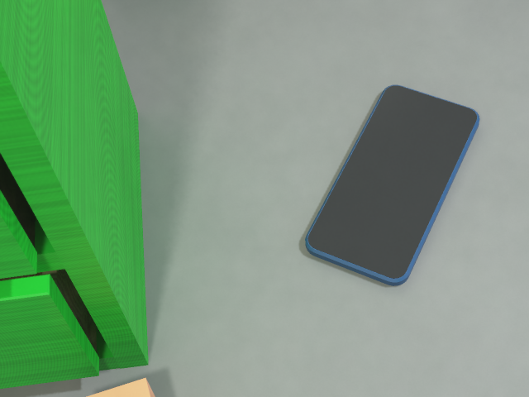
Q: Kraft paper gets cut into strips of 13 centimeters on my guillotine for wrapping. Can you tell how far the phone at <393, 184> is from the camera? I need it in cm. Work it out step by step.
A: Actual size ≈ 7.2 cm
Opposite edges: (346, 160), (441, 204)
Size in the image = √((441 - 346)² + (204 - 160)²) = 105 px
Focal length ≈ 970 px
Distance = focal length · actual size / size in the image = 970 · 7.2 / 105 = 66.5 cm
